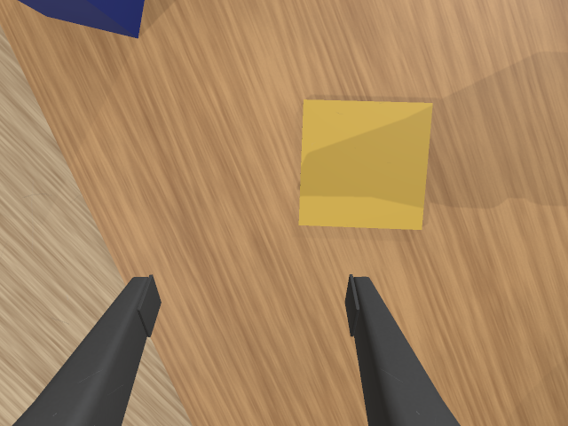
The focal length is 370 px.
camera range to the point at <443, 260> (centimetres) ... 18
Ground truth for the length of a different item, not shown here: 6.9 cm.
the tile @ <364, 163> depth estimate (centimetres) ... 17
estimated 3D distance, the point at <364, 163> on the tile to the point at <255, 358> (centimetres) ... 11
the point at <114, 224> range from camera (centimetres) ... 19
